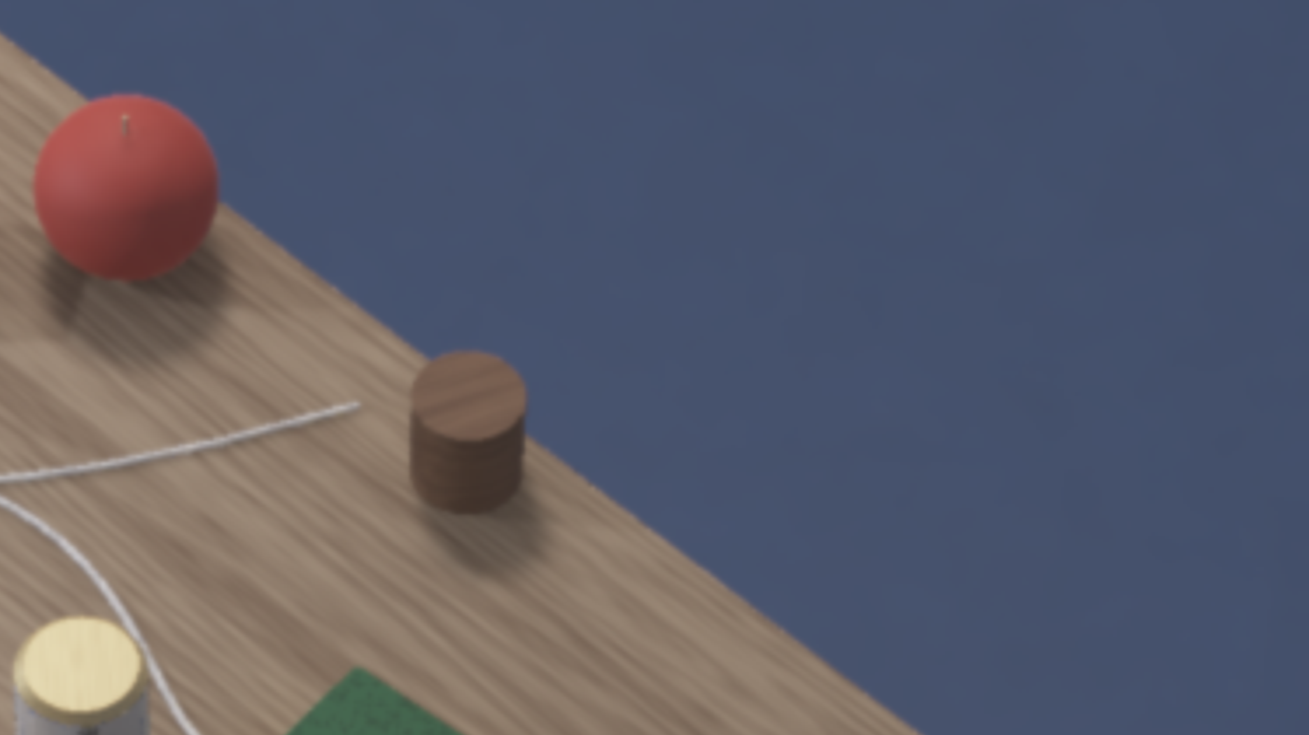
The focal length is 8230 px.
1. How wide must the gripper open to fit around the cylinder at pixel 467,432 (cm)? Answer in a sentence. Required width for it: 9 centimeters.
The cylinder at pixel 467,432 has a width of 5 centimeters.
